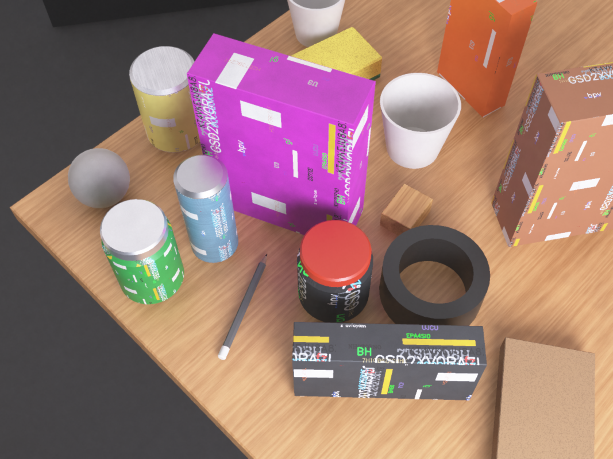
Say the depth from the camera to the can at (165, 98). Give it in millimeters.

843 mm.

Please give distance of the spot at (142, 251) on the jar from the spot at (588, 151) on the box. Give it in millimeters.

431 mm.

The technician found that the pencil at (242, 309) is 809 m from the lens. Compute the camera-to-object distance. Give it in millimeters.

Roughly 809 mm. The 809 m figure must have the wrong number or unit.

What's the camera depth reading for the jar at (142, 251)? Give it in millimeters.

733 mm.

